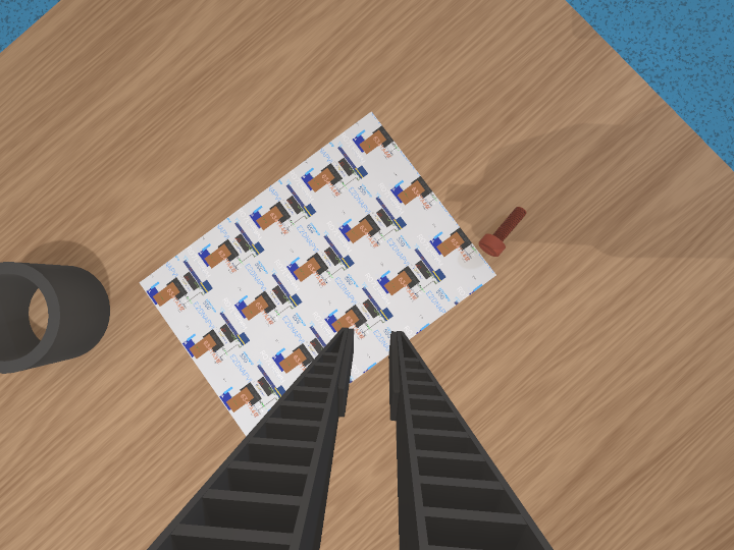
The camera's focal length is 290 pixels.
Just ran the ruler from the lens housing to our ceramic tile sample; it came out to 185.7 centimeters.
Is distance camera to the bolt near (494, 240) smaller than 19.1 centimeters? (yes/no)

no

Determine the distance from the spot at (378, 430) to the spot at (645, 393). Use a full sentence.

In the real scene, the spot at (378, 430) and the spot at (645, 393) are separated by 26.2 centimeters, point to point.

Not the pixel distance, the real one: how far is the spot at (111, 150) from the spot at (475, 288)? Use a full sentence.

The distance from the spot at (111, 150) to the spot at (475, 288) is 40.4 centimeters.

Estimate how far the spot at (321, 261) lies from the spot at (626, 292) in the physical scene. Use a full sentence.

In the real scene, the spot at (626, 292) and the spot at (321, 261) are separated by 30.3 centimeters, point to point.

